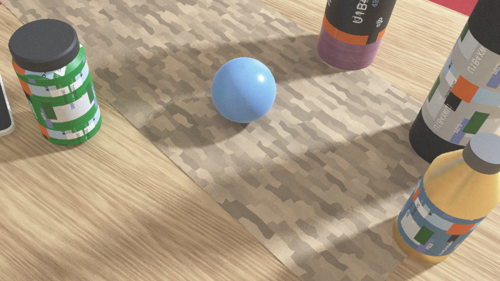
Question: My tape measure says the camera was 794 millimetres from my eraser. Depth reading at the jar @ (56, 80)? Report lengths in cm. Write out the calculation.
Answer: Physical span ≈ 12.9 cm
Endpoints: (32, 21), (84, 141)
Apparent span = √((84 − 32)² + (141 − 21)²) = 131 px
Focal length ≈ 480 px
Depth = focal length × physical span / apparent span = 480 × 12.9 / 131 = 47.3 cm
